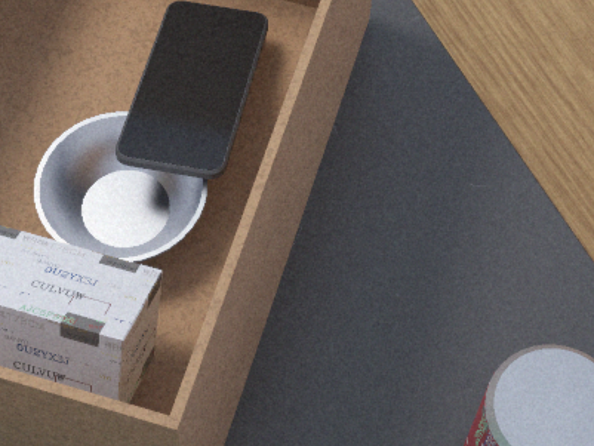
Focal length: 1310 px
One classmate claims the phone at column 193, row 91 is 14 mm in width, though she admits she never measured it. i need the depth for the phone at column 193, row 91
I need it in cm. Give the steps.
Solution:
Actual size: about 7.1 cm
Edges: (142, 73), (244, 104)
Size in the image = sqrt((244 - 142)^2 + (104 - 73)^2) = 107 px
Distance from the camera = focal length * actual size / size in the image = 1310 * 7.1 / 107 = 86.9 cm
